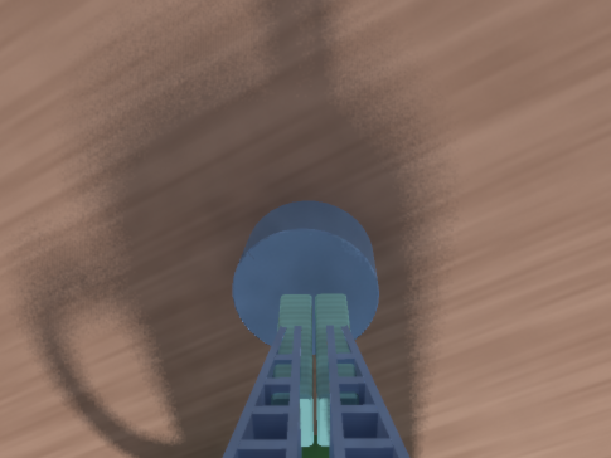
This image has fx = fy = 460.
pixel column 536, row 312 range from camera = 15.2cm
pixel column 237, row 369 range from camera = 16.9cm
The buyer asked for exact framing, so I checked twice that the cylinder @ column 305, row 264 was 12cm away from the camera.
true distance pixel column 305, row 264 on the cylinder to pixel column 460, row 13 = 7.4cm
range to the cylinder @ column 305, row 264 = 12cm
